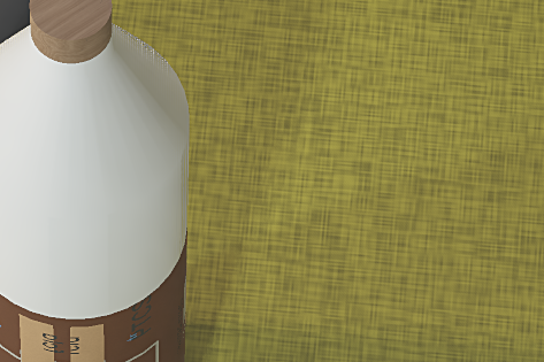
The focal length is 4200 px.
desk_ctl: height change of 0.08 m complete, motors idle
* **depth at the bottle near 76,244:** 1.59 m
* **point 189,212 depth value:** 1.84 m
